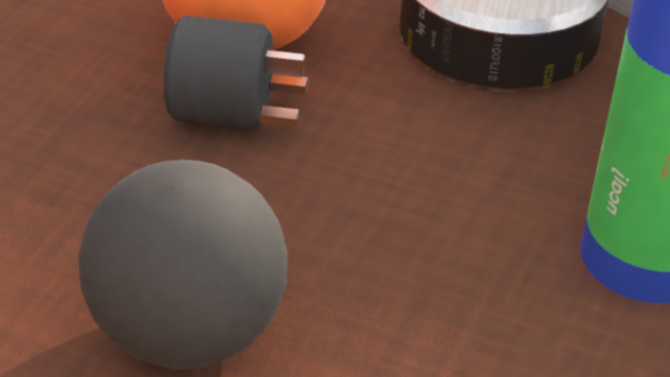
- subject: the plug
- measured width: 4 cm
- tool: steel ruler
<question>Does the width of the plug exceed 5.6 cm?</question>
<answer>Nope.</answer>
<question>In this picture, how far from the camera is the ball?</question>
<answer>The camera is separated from the ball by 40.4 cm.</answer>
